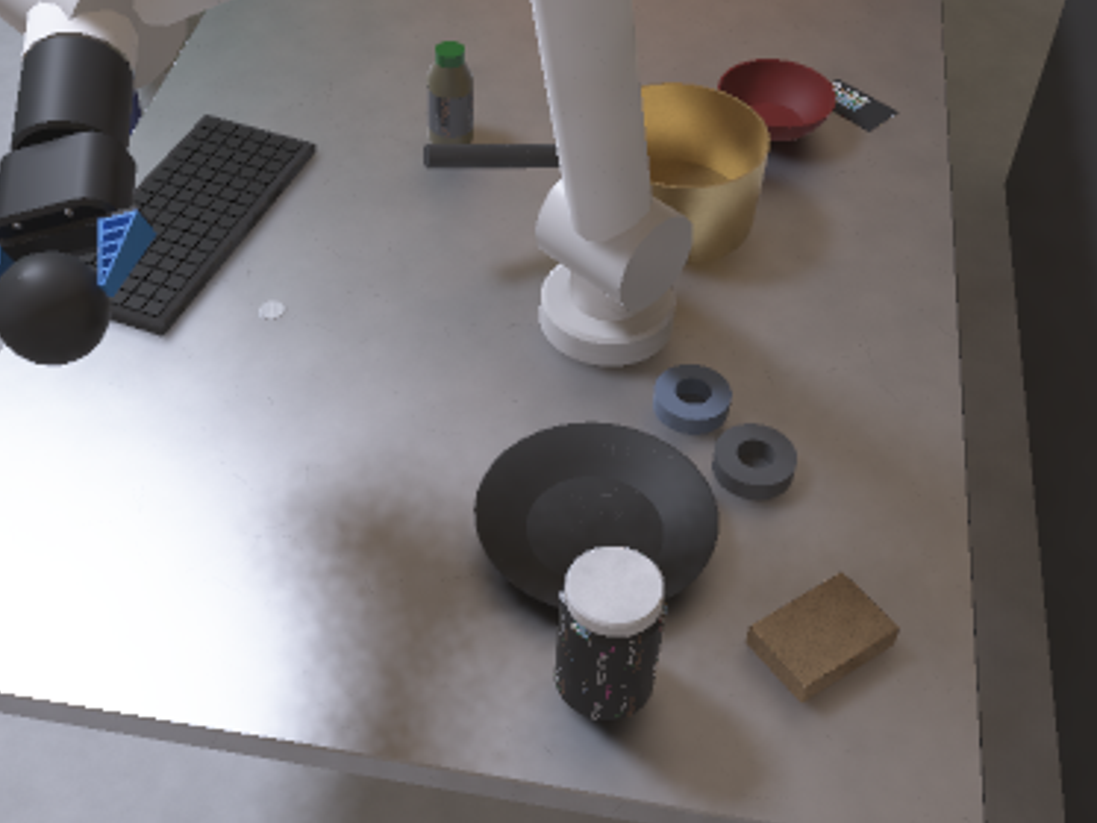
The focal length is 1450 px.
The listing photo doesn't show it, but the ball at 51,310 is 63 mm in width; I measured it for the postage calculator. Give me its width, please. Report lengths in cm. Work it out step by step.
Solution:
Physical span ~ 6.3 cm (given)
No estimate is needed, so the answer is 6.3 cm.
